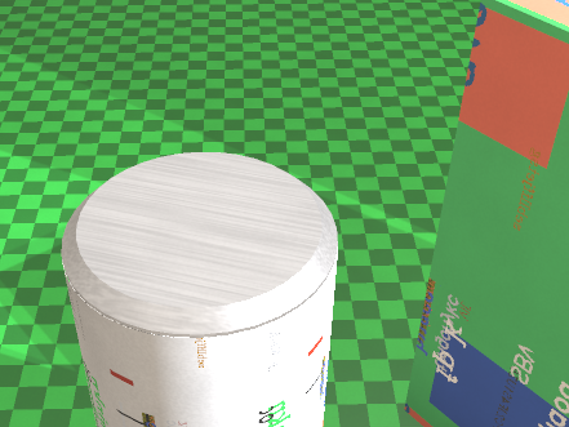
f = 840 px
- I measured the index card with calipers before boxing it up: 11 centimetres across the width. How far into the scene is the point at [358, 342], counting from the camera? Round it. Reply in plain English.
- 33 centimetres, roughly.
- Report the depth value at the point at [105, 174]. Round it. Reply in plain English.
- It's 42 centimetres away.
